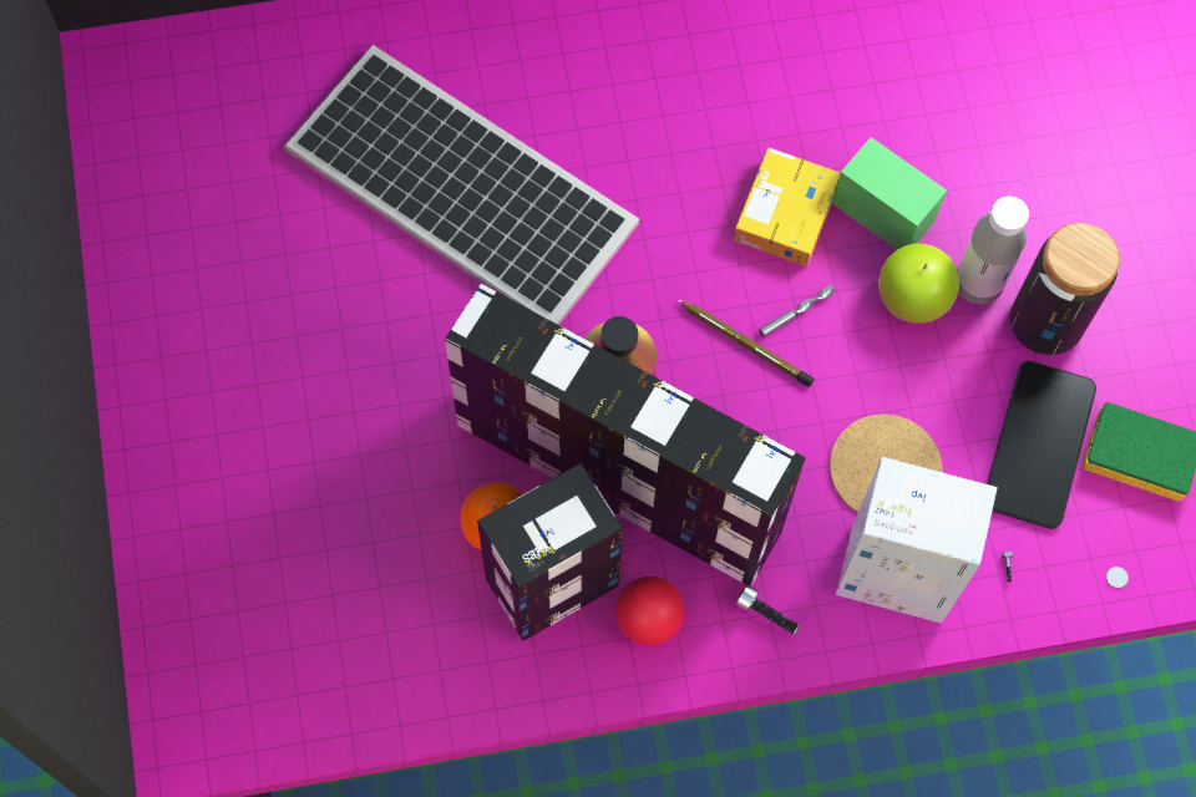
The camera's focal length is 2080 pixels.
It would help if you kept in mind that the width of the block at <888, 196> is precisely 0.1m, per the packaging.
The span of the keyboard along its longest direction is 0.3m.
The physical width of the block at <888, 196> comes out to 0.1m.
